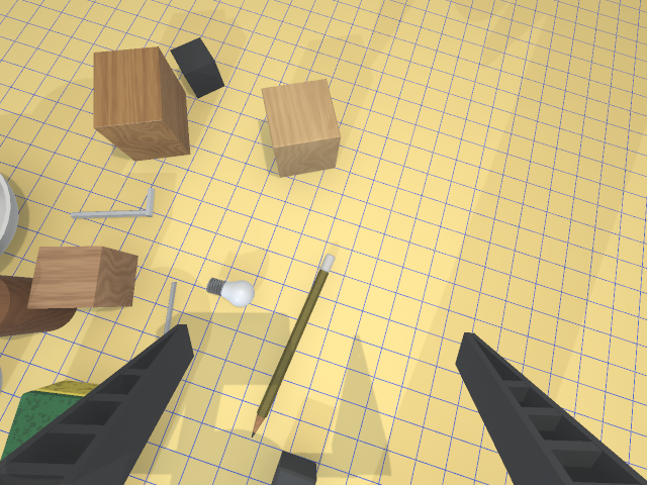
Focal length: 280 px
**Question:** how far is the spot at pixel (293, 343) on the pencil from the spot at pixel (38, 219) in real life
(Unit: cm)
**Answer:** About 22.9 cm.

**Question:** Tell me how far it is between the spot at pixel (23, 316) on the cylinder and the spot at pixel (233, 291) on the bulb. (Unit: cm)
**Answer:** About 12.6 cm.

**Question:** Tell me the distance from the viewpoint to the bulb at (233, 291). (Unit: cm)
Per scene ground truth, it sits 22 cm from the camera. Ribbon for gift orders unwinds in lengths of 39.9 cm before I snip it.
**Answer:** 22 cm.

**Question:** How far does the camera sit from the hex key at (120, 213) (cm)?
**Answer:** About 24.4 cm.

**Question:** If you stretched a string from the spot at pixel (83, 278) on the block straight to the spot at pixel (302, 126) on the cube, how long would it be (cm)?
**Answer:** About 19.2 cm.

